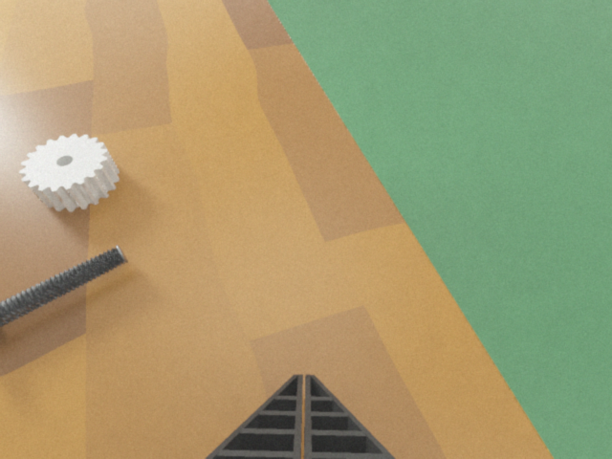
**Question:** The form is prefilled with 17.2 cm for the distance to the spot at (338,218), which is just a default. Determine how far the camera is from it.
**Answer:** 18.9 cm.

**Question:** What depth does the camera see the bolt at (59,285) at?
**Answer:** 14.8 cm.

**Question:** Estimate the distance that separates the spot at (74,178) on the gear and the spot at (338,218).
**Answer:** 13.7 cm.

